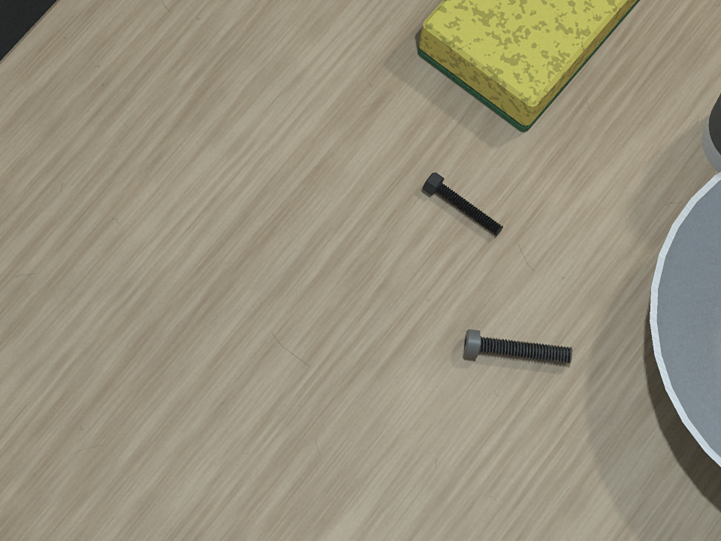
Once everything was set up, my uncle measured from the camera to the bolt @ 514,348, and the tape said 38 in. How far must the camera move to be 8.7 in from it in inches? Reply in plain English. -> That comes to 29.3 in.
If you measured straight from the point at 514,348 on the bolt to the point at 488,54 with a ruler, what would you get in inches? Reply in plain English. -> Straight line: 5.8 in.
